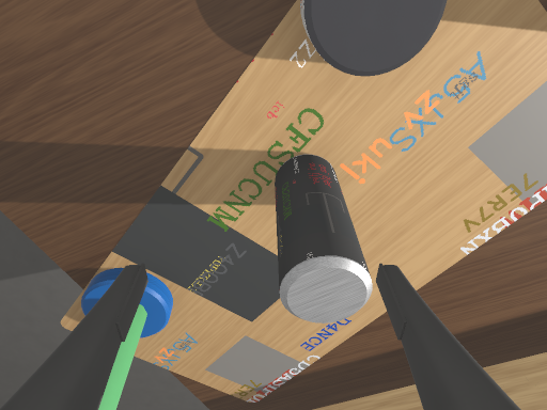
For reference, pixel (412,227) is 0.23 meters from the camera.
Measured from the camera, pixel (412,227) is 0.23 meters away.
